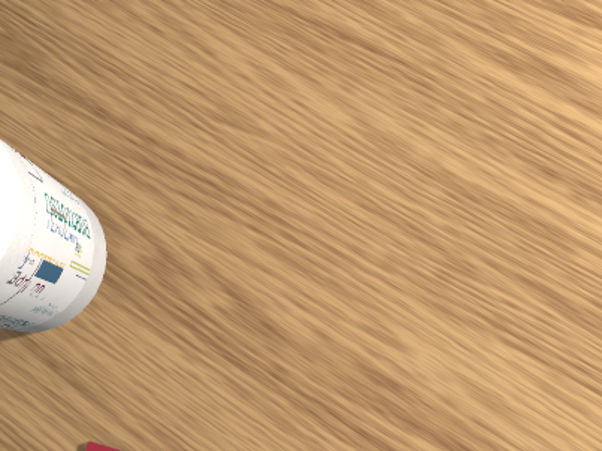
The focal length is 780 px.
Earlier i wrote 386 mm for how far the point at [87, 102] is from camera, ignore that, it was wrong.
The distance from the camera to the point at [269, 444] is 262 mm.
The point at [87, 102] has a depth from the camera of 293 mm.
